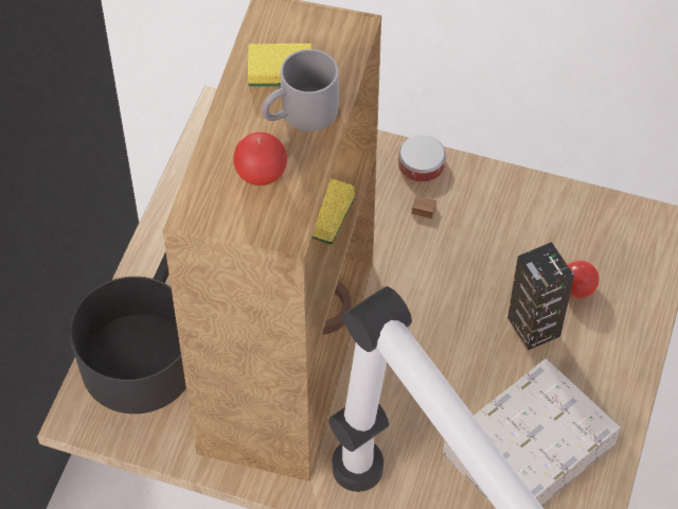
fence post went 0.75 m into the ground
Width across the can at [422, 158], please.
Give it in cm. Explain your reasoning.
Depth ~ 296.0 cm
Endpoints: (398, 158), (445, 158)
Apparent size = 445 - 398 = 47 px
Focal length ~ 1650 px
True size = depth * apparent size / focal length = 296.0 * 47 / 1650 = 8.4 cm
